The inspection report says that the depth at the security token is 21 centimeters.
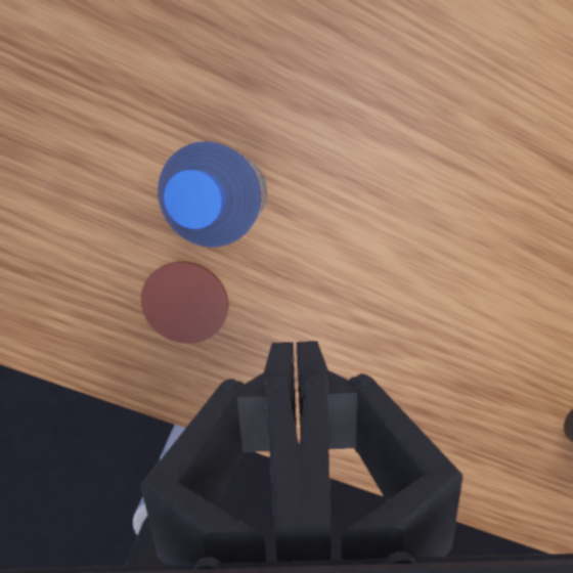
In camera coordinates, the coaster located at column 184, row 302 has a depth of 33 centimeters.
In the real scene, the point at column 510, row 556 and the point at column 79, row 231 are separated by 36 centimeters, point to point.
